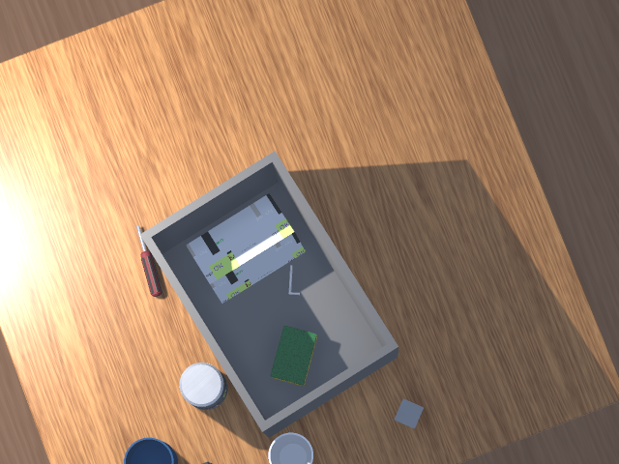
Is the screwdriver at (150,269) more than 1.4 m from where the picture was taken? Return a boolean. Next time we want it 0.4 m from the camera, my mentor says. True
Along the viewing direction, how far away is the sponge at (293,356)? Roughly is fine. Around 4 m
